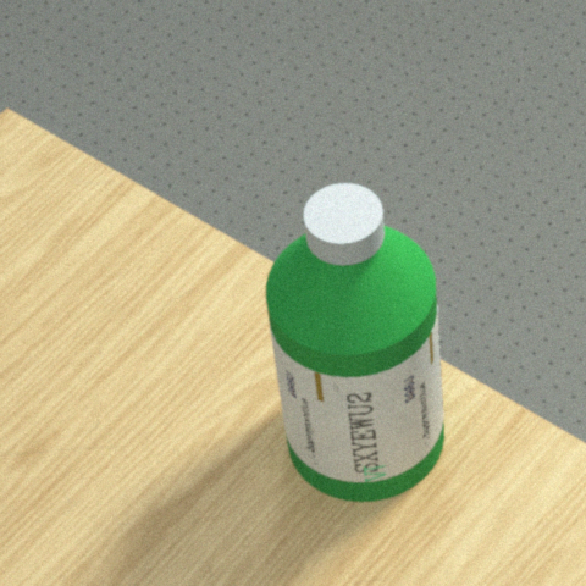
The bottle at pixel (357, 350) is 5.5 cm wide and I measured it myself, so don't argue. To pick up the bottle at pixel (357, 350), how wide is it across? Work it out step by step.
True size ≈ 5.5 cm (as stated)
No estimate is needed, so the answer is 5.5 cm.
